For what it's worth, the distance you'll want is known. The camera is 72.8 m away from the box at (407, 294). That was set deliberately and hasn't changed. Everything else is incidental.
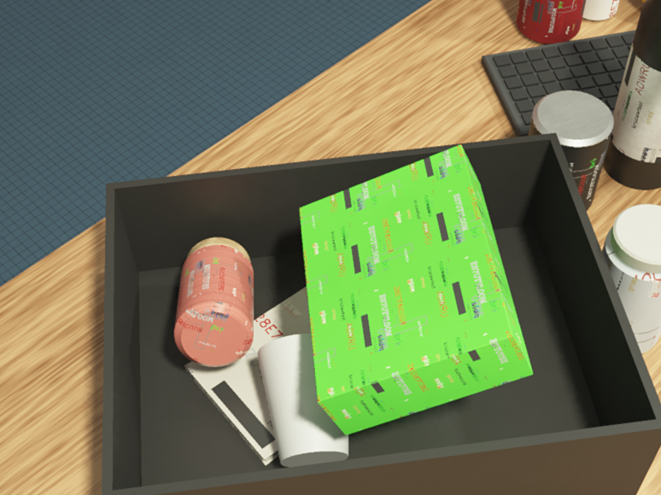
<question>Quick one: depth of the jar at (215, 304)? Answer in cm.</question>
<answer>The jar at (215, 304) sits about 79.8 centimeters away.</answer>
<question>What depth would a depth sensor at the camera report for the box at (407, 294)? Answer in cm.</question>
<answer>That 72.8 m doesn't fit this picture. I'd estimate 72.8 centimeters.</answer>
